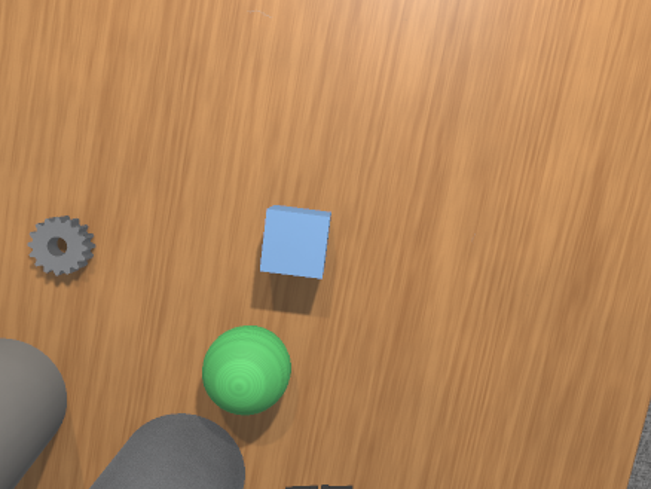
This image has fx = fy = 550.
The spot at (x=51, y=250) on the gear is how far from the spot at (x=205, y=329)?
8.5 cm
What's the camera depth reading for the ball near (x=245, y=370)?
25.6 cm
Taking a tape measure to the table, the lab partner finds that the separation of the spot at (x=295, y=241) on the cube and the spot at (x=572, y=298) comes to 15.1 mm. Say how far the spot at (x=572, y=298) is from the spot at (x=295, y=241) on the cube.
About 15.1 cm, going by the photo. Is 15.1 mm a typo?
